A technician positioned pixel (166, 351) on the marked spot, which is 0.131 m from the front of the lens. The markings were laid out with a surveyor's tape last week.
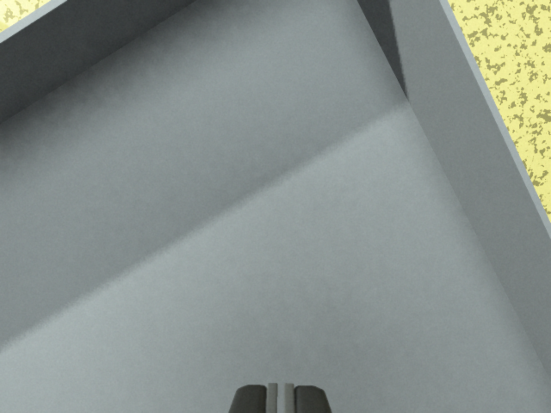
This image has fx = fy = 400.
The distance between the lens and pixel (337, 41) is 0.117 m.
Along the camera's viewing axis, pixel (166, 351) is 0.131 m out.
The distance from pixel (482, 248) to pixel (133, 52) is 0.122 m.
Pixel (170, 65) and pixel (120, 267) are 0.062 m apart.
